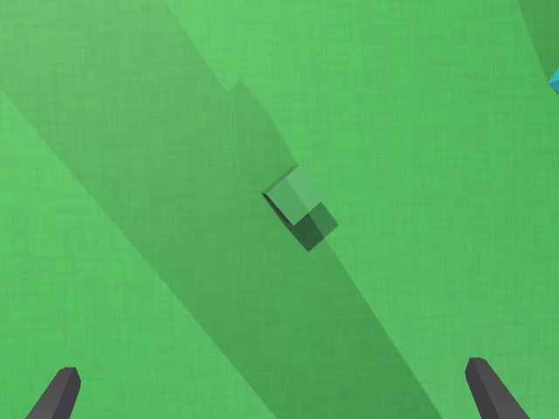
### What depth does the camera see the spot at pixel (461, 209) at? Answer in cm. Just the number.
23.4

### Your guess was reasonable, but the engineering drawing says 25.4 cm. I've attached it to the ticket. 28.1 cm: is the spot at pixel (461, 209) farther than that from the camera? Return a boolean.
false

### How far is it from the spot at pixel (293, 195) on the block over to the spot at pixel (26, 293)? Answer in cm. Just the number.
13.6

